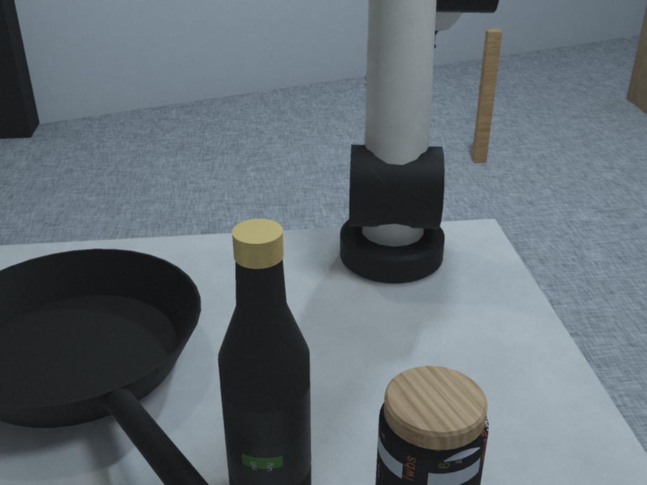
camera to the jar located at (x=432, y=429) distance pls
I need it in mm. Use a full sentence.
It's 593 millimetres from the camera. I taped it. The camera sees the jar located at (x=432, y=429) at a depth of 593 mm.
